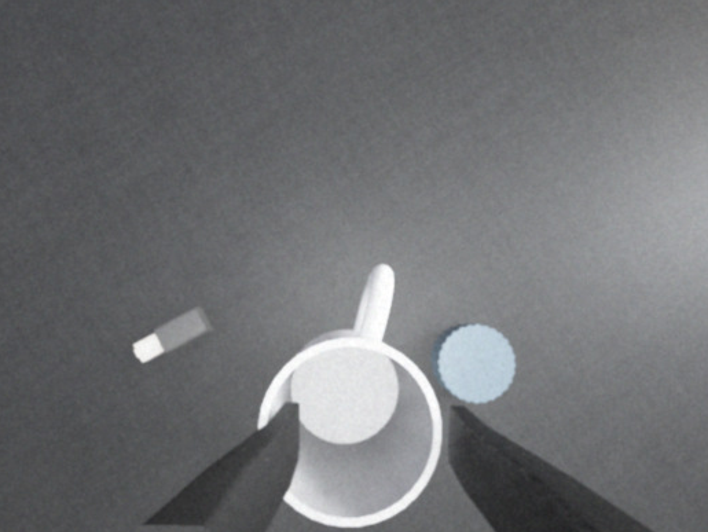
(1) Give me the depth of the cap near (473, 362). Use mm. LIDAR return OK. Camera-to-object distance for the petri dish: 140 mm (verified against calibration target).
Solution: 226 millimetres
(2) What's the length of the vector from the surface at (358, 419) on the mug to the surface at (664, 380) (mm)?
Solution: 198 millimetres
